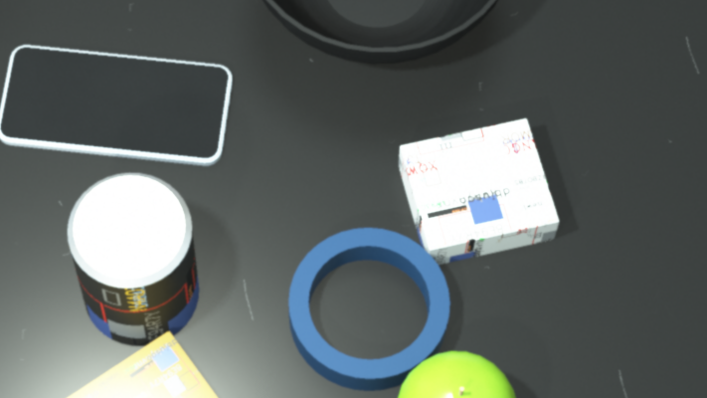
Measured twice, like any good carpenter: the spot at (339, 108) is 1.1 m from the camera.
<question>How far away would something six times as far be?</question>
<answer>6.6 m.</answer>
